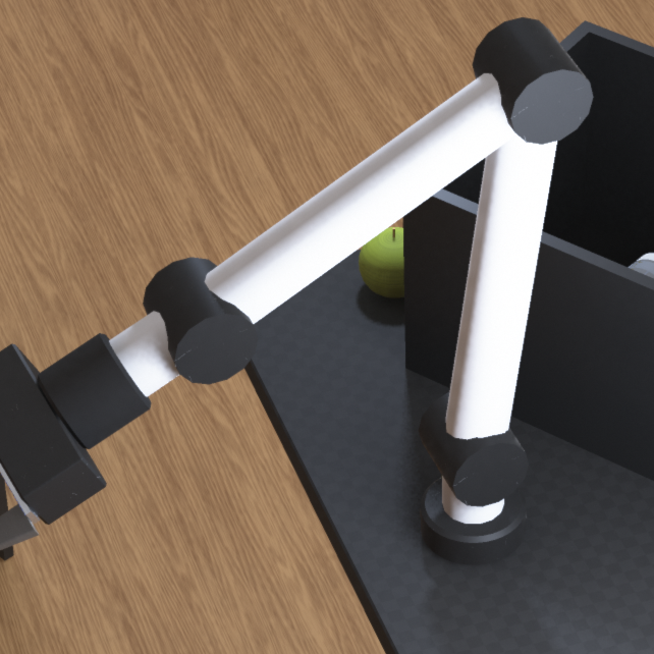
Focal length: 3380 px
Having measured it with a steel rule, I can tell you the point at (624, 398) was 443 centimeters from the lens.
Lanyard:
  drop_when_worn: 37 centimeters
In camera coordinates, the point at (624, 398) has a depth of 443 centimeters.
